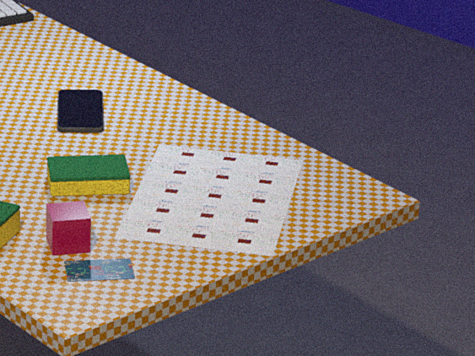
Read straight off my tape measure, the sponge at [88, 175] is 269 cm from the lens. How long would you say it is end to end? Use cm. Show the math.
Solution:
Depth ≈ 269.0 cm (your figure)
Endpoints: (47, 176), (129, 173)
Size in pixels = √((129 − 47)² + (176 − 173)²) = 82 px
Focal length ≈ 1970 px
Actual size = depth × size in pixels / focal length = 269.0 × 82 / 1970 = 11.2 cm
